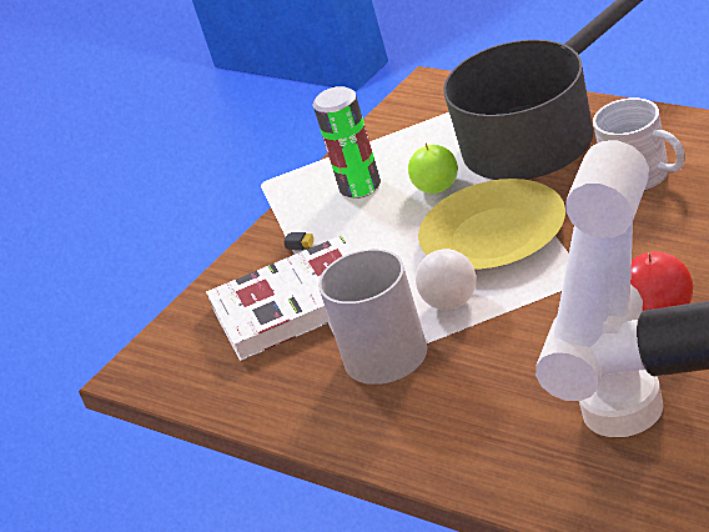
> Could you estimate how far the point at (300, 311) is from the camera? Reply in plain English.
Roughly 1.97 metres.
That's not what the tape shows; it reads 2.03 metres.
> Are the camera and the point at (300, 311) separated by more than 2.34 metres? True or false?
False
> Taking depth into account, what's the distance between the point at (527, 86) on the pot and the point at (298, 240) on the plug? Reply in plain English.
It comes to 0.37 metres.
